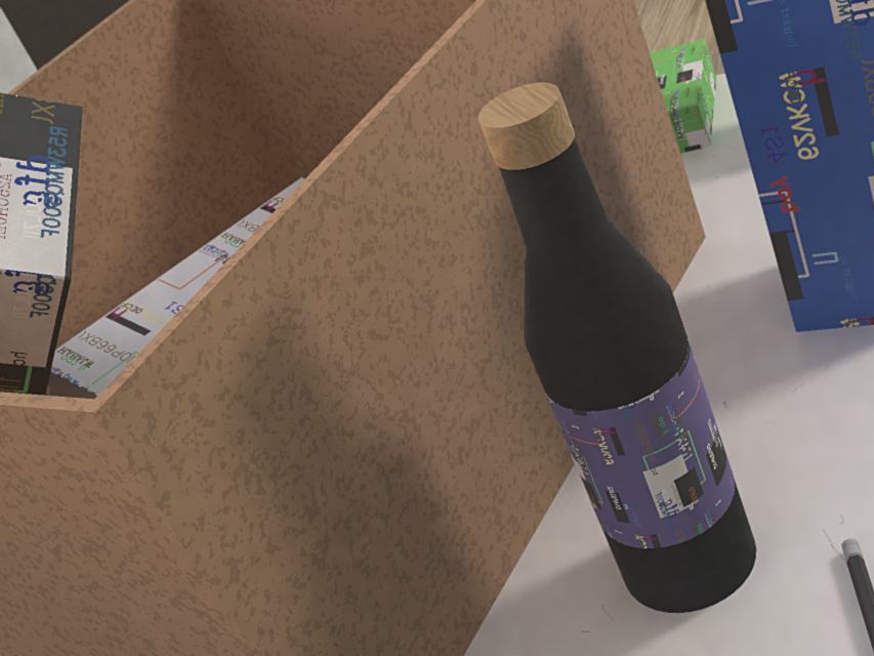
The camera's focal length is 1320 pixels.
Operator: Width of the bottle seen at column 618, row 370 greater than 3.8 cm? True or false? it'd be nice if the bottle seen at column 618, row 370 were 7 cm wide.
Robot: true
